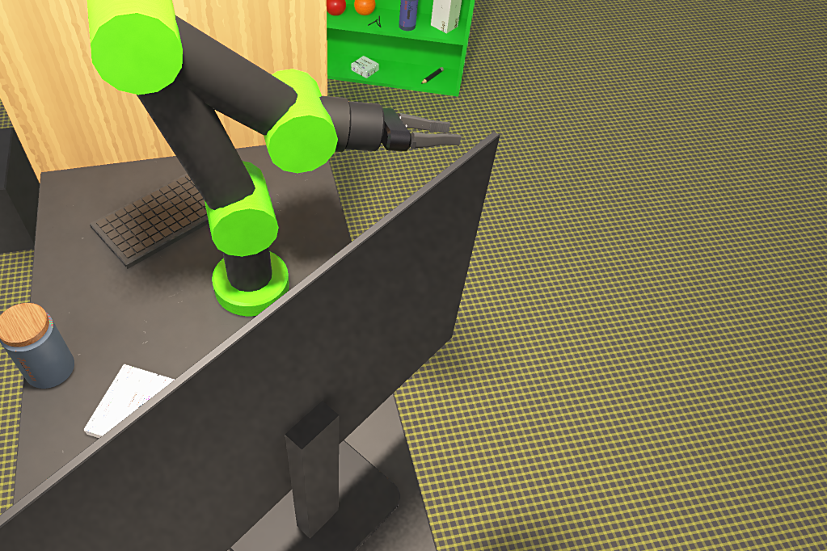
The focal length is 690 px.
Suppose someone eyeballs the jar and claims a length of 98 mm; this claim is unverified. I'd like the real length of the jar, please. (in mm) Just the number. 137
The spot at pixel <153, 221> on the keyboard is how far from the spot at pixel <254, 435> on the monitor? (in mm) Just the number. 708
